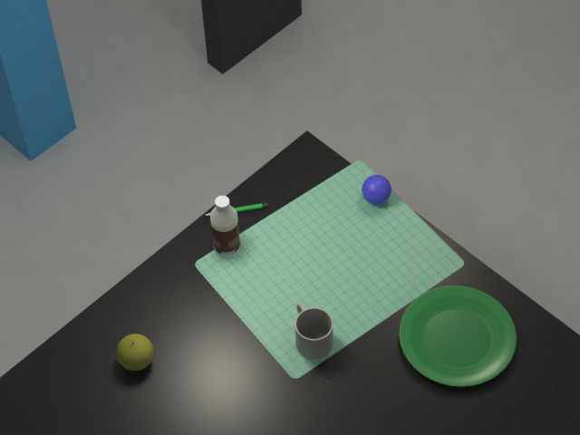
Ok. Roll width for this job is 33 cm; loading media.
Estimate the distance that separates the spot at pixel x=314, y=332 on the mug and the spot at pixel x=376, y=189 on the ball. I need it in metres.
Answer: approx. 0.36 metres
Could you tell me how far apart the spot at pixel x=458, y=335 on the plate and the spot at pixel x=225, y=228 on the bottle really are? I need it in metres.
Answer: approx. 0.54 metres
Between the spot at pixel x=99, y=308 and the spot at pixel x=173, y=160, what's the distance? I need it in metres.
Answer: approx. 1.31 metres
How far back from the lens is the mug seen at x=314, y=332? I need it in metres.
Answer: approx. 2.9 metres
